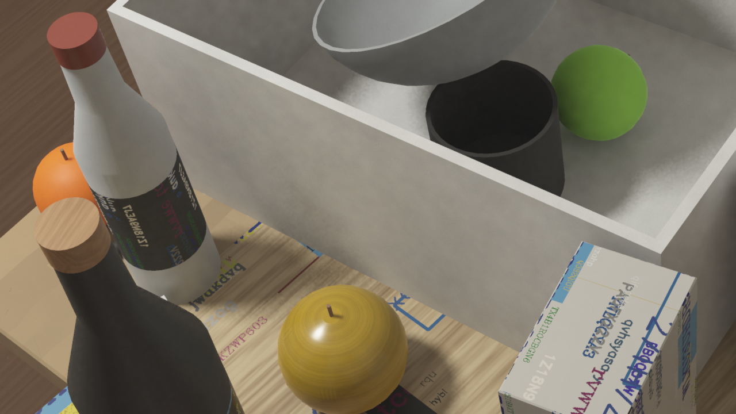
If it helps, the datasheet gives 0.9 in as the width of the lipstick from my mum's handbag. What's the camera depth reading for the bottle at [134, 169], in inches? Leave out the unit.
35
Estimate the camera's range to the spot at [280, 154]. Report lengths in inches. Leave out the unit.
36.8
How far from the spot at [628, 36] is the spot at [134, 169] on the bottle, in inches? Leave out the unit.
15.7
